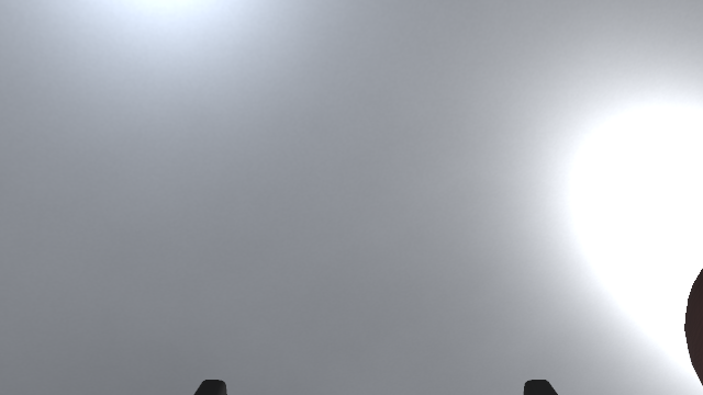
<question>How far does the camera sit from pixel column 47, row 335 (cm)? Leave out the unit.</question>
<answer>14.8</answer>
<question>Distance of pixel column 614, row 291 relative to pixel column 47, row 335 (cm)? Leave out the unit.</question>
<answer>14.5</answer>
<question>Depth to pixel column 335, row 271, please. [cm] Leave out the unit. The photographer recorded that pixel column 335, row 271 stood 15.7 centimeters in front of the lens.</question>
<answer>15.7</answer>
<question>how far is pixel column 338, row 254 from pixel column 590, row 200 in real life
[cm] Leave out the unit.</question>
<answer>6.4</answer>
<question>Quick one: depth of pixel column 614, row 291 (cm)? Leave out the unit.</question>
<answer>18.3</answer>
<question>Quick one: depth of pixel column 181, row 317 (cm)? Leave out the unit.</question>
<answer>15.4</answer>
